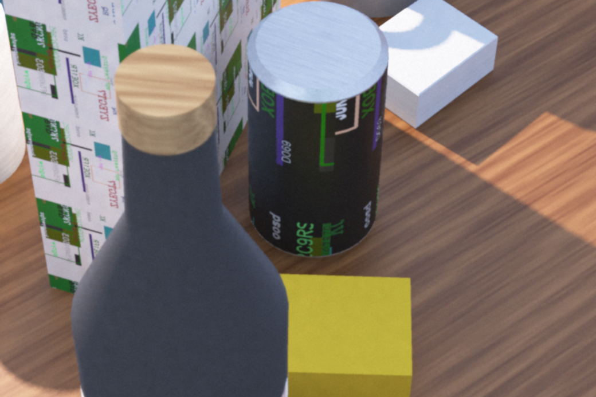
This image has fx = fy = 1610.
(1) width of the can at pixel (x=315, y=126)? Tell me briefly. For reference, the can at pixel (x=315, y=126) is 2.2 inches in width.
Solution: No need to estimate: it's 2.2 inches.
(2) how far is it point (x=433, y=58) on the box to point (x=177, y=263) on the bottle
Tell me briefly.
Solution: Straight line: 13.1 inches.
